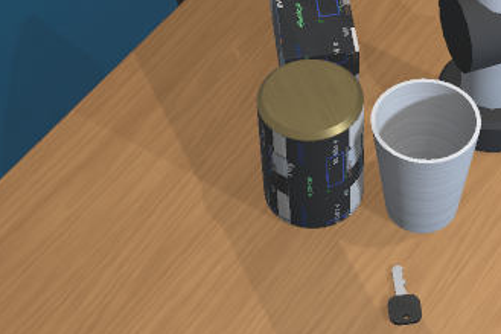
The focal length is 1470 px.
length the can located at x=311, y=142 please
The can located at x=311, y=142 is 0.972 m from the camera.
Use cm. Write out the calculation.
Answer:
Depth ~ 97.2 cm (from the question)
Edge pixels: (309, 60), (309, 228)
Span in pixels = 228 - 60 = 168 px
Real span = depth * span in pixels / focal length = 97.2 * 168 / 1470 = 11.1 cm
